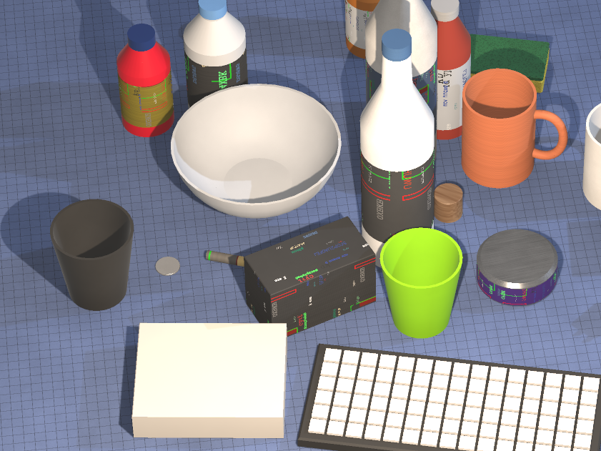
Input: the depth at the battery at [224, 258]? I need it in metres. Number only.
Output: 3.54
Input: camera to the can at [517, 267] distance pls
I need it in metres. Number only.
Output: 3.48
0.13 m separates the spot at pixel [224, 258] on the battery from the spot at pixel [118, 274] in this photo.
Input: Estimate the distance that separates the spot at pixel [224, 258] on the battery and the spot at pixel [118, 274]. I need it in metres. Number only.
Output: 0.13
